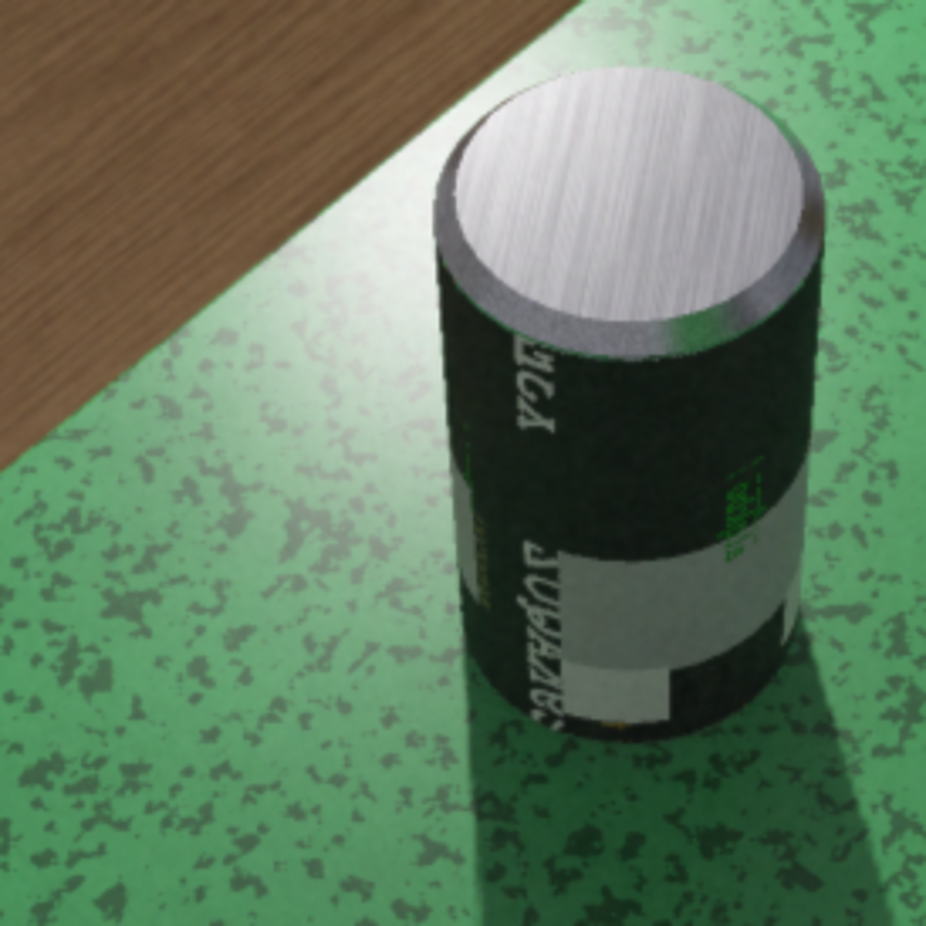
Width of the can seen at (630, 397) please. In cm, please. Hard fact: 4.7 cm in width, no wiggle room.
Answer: 4.7 cm.
